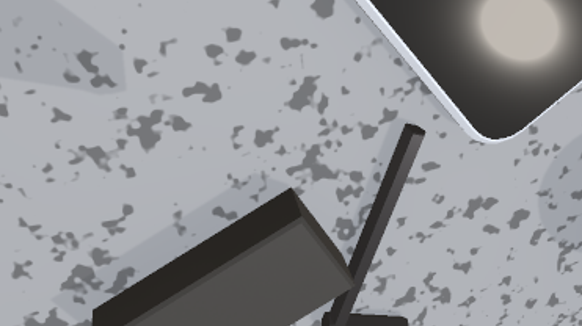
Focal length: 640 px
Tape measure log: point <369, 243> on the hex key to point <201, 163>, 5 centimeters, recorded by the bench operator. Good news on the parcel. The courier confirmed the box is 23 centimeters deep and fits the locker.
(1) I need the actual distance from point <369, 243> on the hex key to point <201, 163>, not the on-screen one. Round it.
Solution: 5 centimeters.
